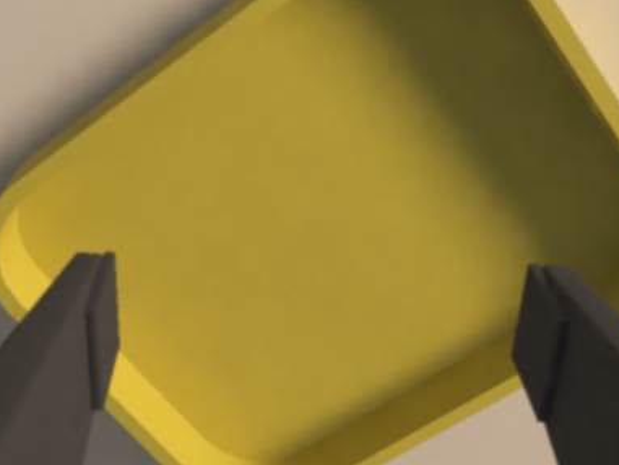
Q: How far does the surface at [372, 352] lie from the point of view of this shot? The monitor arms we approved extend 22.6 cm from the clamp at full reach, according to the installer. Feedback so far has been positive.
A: About 26.9 cm
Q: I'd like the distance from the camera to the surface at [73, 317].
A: About 11 cm
